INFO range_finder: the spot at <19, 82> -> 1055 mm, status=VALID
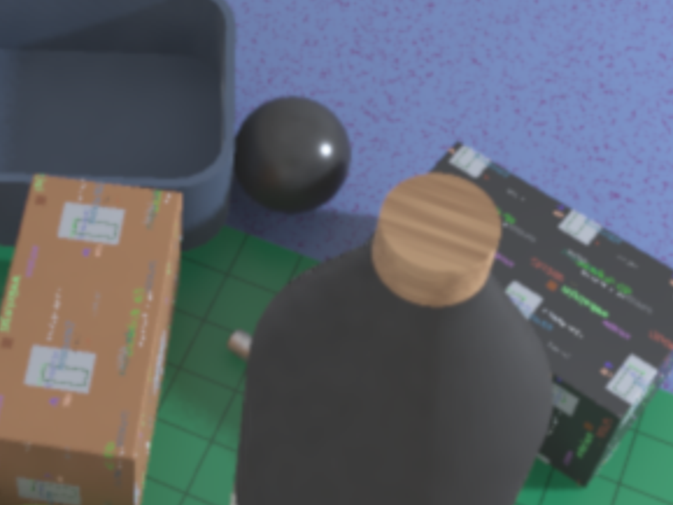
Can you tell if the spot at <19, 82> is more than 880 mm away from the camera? yes
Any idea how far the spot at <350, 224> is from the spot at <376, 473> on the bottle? 455 mm
